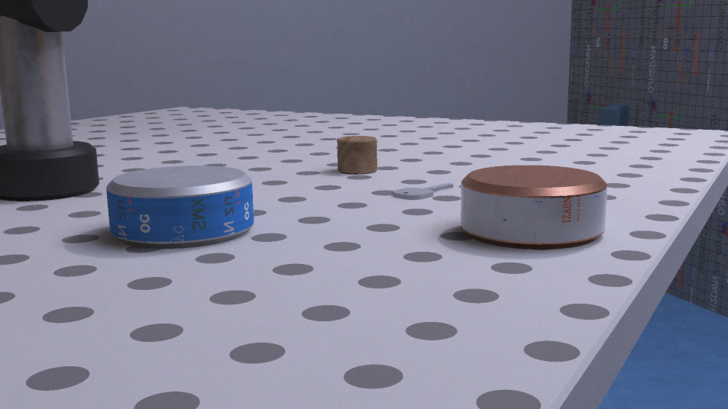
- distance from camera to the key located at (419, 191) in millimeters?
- It's 605 mm away.
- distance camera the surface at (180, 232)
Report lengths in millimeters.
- The depth is 465 mm.
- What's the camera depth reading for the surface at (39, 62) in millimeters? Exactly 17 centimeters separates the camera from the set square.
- Looks like 605 mm.
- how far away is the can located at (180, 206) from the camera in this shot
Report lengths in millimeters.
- 462 mm from the camera.
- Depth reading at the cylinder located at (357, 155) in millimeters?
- 696 mm, roughly.
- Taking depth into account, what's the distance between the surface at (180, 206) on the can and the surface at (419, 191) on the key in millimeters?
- About 202 mm.
